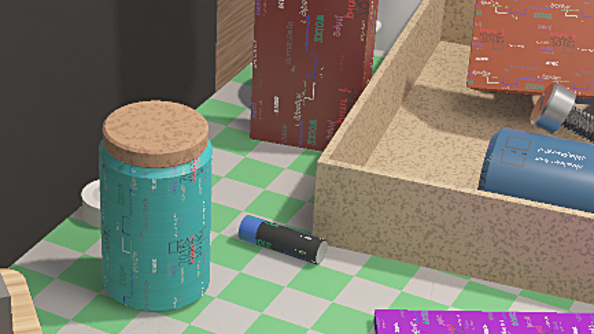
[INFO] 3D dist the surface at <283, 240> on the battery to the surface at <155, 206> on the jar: 15.2 centimetres.
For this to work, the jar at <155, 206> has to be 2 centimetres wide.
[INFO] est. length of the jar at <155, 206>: 15.5 centimetres.
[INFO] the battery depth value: 117.8 centimetres.
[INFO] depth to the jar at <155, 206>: 106.4 centimetres.
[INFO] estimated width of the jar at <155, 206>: 8 centimetres.
